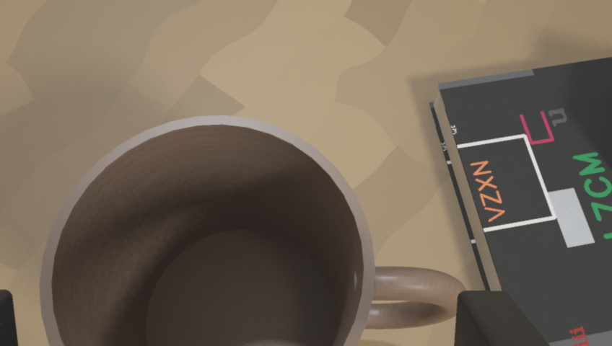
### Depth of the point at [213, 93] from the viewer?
approx. 294 mm

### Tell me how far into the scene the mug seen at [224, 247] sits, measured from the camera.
approx. 259 mm

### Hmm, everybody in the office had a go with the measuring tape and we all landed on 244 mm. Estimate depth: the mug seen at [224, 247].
244 mm

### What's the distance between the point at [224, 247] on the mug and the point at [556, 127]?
approx. 155 mm

